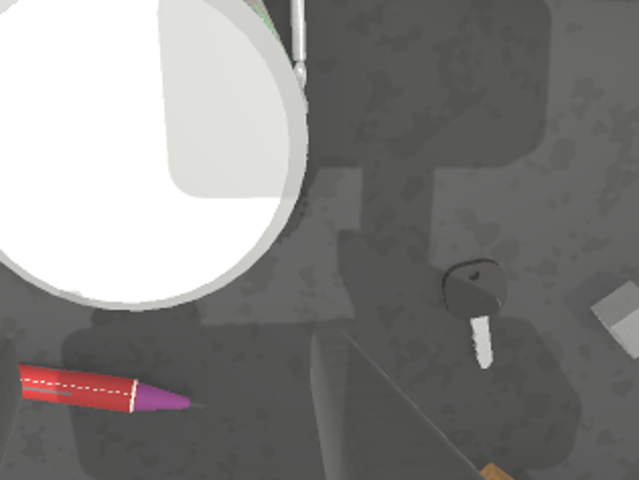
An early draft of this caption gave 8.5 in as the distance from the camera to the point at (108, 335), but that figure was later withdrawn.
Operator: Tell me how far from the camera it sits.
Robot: 11.2 in.
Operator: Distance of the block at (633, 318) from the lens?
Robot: 11.3 in.
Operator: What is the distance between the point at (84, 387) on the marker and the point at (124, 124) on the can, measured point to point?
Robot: 6.4 in.
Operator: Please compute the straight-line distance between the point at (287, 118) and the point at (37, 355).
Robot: 7.2 in.
